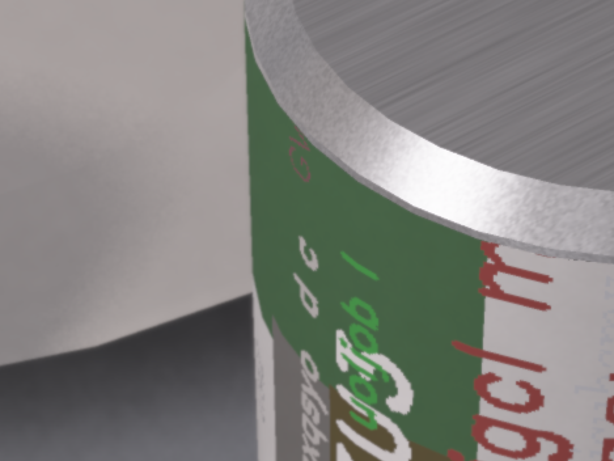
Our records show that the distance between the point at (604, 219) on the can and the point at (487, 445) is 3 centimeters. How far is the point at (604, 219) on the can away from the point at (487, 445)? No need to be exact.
3 centimeters
